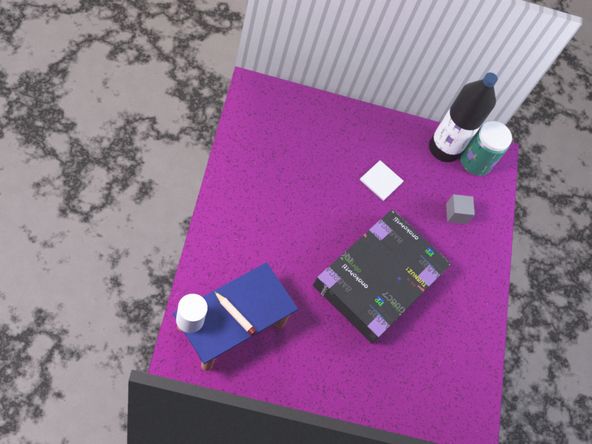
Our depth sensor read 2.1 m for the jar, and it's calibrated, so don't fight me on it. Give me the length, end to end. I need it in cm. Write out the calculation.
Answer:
Depth = 210.0 cm (your figure)
Edge pixels: (469, 172), (503, 124)
Size in pixels = √((503 - 469)² + (172 - 124)²) = 59 px
Focal length ≈ 820 px
Actual size = depth · size in pixels / focal length = 210.0 · 59 / 820 = 15.1 cm
